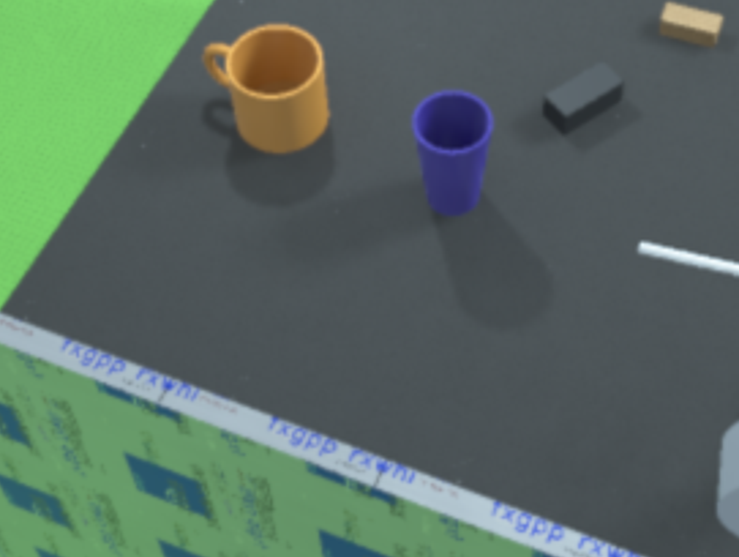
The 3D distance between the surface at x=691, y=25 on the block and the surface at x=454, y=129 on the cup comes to 29 cm.
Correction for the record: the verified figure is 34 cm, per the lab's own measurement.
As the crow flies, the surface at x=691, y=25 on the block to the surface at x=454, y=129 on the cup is 34 cm.
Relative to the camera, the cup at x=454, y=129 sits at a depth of 159 cm.
